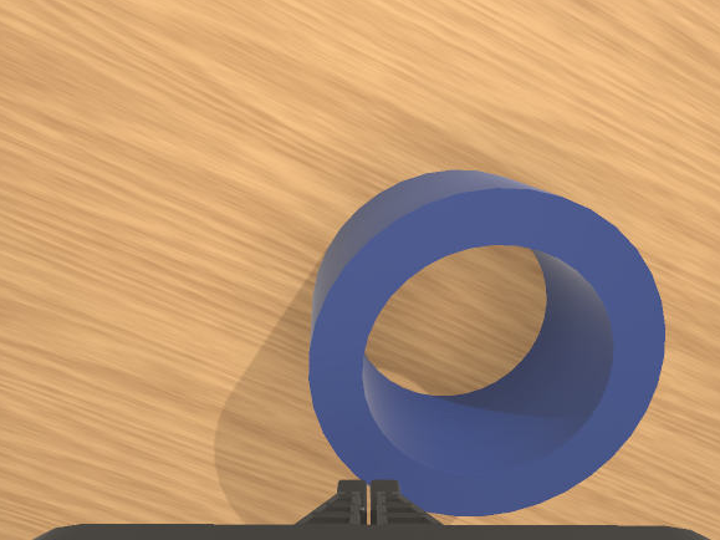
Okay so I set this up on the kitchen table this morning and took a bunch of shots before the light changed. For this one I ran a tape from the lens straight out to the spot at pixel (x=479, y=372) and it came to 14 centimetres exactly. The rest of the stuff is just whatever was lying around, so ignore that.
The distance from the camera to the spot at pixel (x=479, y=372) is 14 centimetres.
